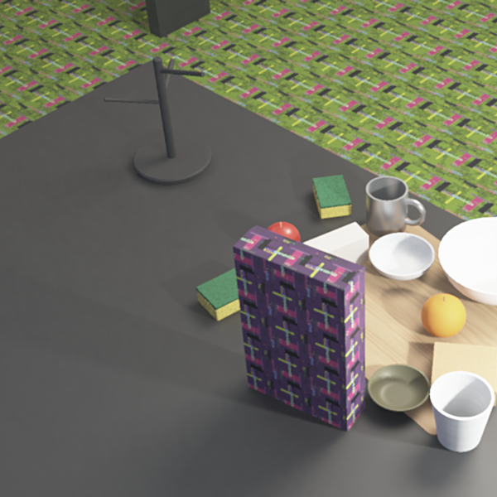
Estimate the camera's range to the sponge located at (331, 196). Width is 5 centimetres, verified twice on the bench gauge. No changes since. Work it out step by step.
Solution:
Actual span = 5.0 cm (from the question)
Opposite edges: (316, 198), (348, 194)
Span in pixels = √((348 - 316)² + (198 - 194)²) = 32 px
Focal length ≈ 1040 px
Distance = focal length × actual span / span in pixels = 1040 × 5.0 / 32 = 162.5 cm
